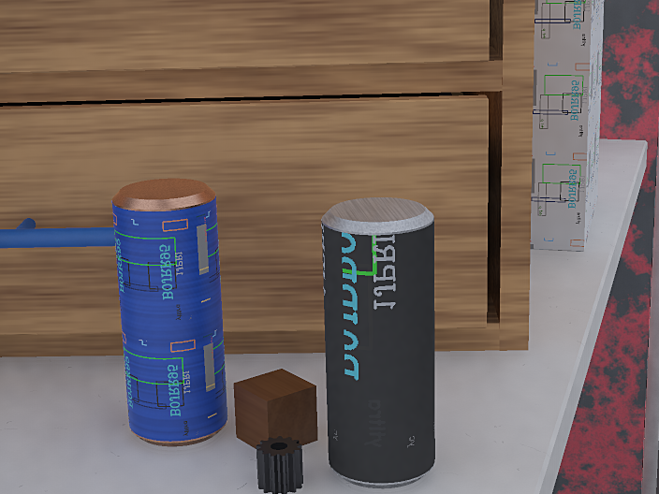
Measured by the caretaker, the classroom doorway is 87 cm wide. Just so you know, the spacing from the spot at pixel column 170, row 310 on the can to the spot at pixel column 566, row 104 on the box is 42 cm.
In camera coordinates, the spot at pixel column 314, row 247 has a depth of 75 cm.
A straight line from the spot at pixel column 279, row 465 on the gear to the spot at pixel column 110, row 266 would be 21 cm long.
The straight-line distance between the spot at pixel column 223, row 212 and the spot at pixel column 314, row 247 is 6 cm.
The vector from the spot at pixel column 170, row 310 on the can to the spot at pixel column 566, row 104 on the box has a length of 42 cm.
